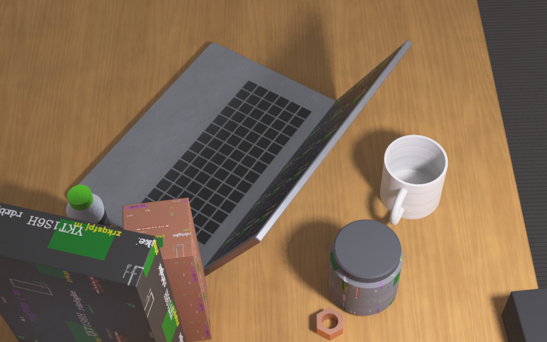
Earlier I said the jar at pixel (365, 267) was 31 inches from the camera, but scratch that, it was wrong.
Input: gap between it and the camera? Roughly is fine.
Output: The camera is separated from the jar at pixel (365, 267) by 40 inches.
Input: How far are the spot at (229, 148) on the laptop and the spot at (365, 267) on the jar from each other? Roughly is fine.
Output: The segment joining the spot at (229, 148) on the laptop and the spot at (365, 267) on the jar has a length of 12 inches.
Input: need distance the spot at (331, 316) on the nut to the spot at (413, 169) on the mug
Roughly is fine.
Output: The Euclidean distance from the spot at (331, 316) on the nut to the spot at (413, 169) on the mug measures 10 inches.
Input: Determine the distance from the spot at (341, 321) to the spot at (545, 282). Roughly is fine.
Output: Taking depth into account, the spot at (341, 321) and the spot at (545, 282) are 48 inches apart.
